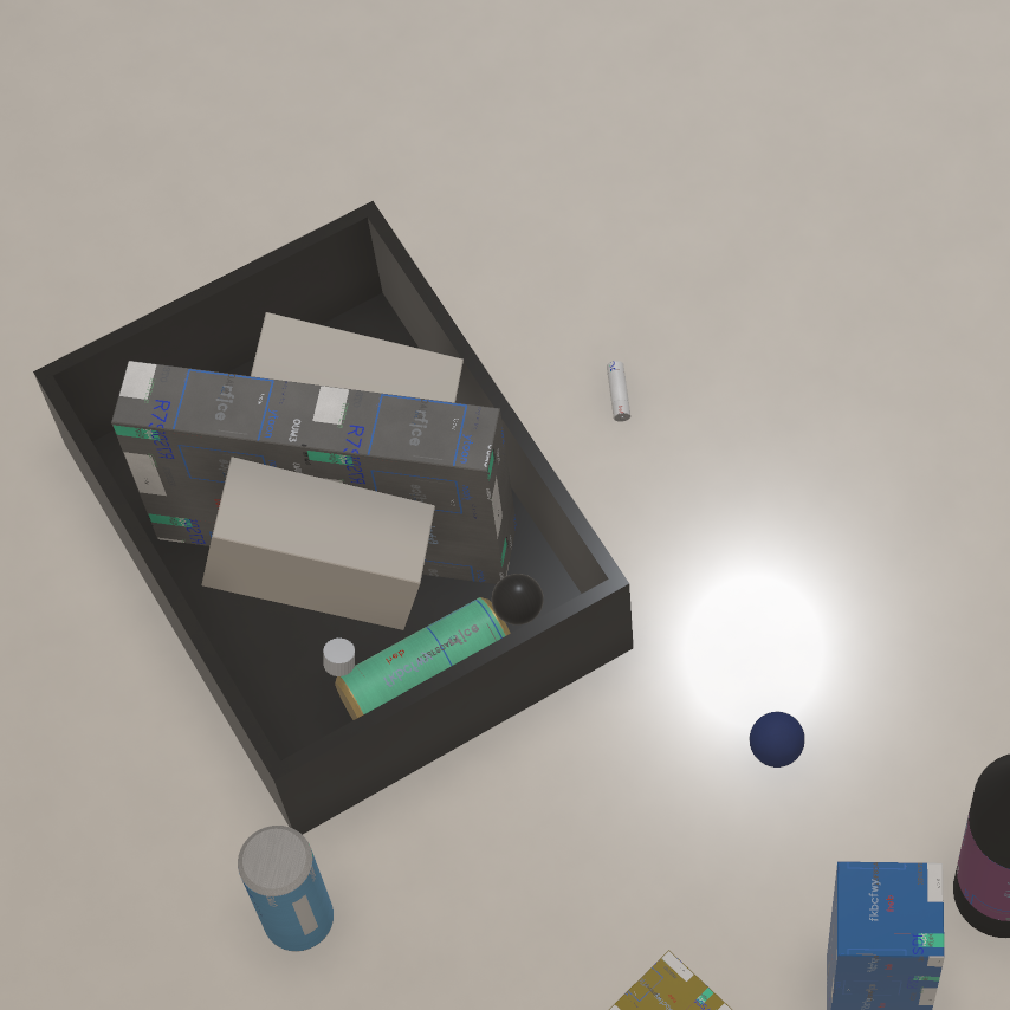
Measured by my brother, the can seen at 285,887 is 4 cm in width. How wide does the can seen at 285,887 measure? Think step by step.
True size ≈ 4.0 cm (as stated)
So the width is 4.0 cm.
